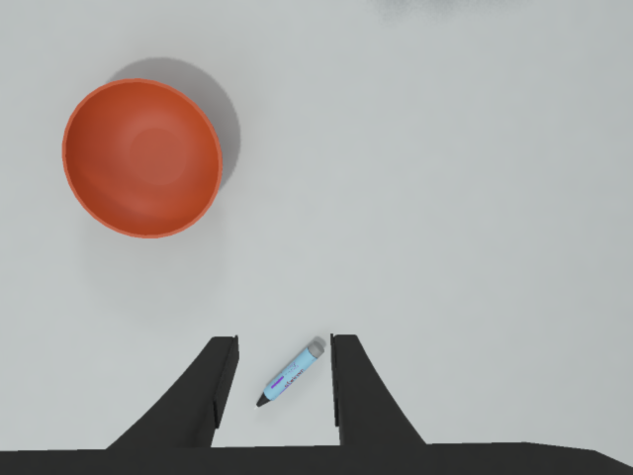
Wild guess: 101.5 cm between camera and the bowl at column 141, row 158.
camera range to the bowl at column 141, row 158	44.5 cm
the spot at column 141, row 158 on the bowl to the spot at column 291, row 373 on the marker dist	25.5 cm
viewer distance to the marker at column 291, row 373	49.1 cm
